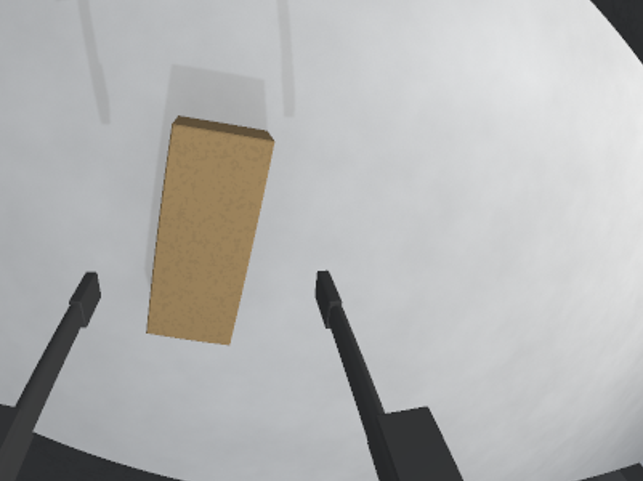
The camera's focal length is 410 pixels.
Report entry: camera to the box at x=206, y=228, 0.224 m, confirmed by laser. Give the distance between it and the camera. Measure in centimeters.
22.4 cm
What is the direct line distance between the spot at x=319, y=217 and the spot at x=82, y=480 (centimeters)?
about 199.9 cm
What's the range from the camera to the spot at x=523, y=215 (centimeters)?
about 32.6 cm
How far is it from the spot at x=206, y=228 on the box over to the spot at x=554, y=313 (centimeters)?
about 37.3 cm
